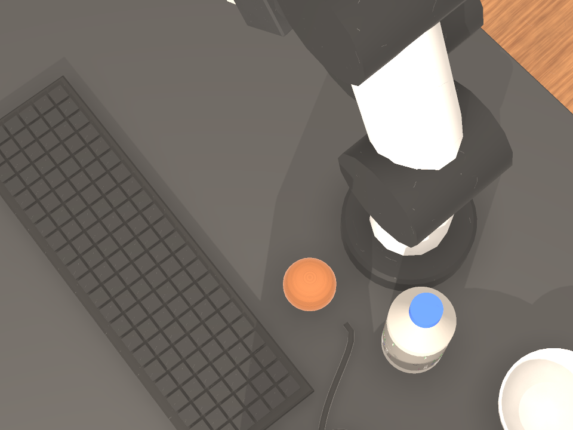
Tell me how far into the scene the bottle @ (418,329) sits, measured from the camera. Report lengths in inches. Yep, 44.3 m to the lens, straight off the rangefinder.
It looks closer to 44.3 inches, so I'd double-check that 44.3 m.
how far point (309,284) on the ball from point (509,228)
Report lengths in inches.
I'd say 9 inches.
